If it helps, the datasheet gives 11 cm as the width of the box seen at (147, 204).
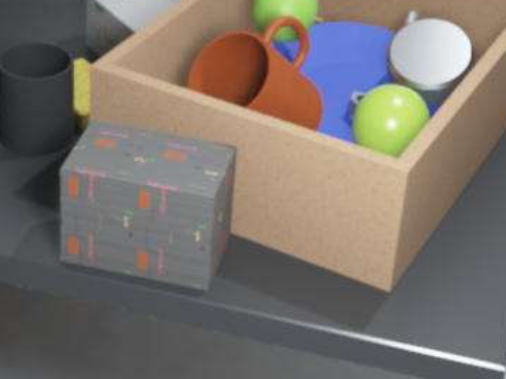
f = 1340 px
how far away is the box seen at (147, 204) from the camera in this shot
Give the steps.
True size ≈ 11.0 cm (as stated)
Opposite edges: (61, 189), (230, 220)
Apparent size = √((230 − 61)² + (220 − 189)²) = 172 px
Distance from the camera = focal length × true size / apparent size = 1340 × 11.0 / 172 = 85.7 cm
